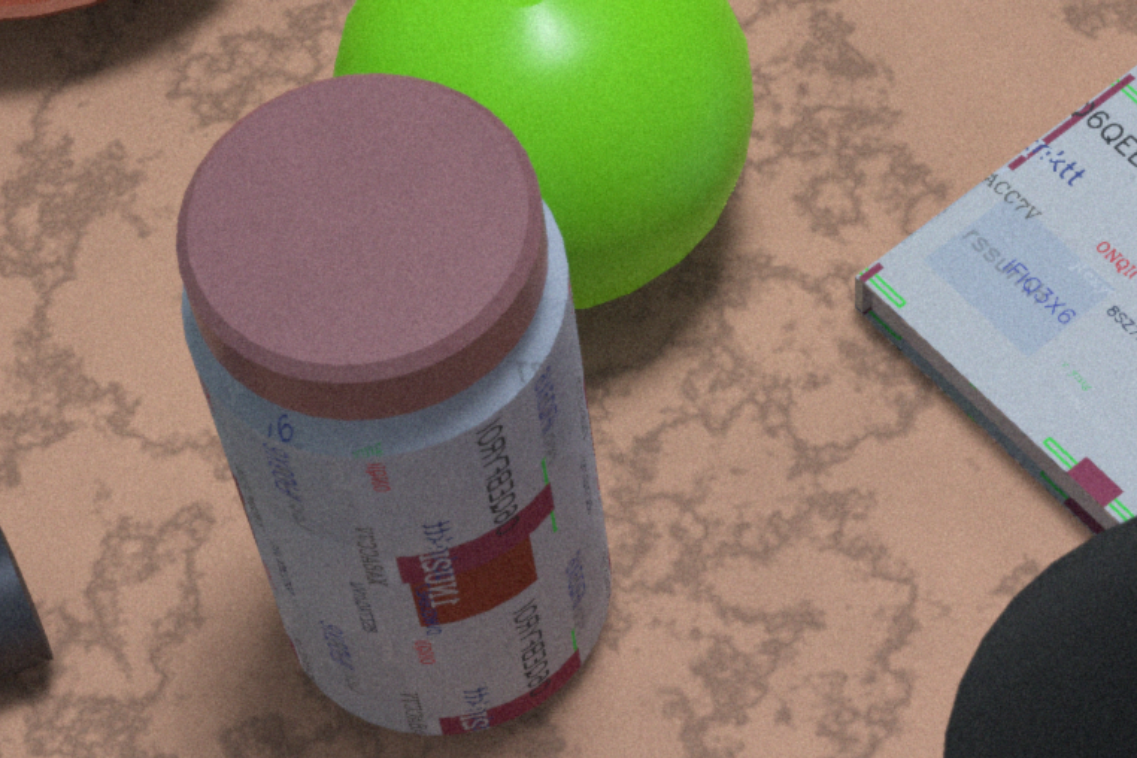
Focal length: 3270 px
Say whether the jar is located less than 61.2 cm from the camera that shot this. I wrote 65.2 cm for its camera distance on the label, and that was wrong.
Yes.
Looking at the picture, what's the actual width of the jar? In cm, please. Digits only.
5.9
